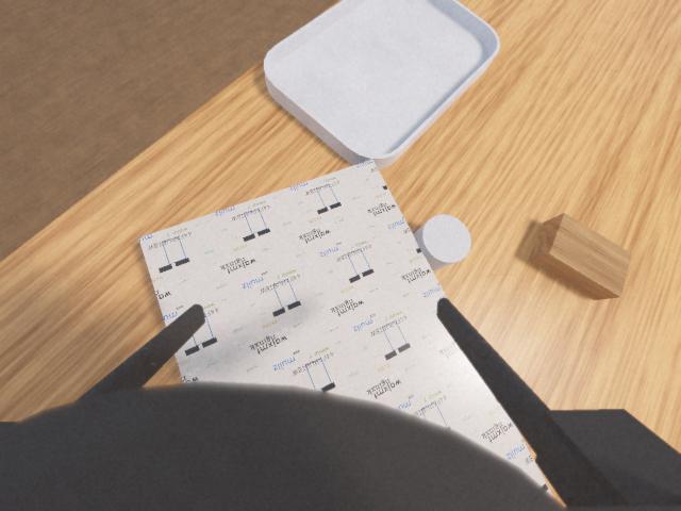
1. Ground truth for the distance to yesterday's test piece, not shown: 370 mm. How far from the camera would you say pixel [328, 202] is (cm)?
19.4
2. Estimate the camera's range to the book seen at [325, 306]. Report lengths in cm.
17.4
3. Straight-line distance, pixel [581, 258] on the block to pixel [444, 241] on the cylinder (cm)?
11.1
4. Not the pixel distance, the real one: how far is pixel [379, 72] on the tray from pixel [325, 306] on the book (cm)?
22.1
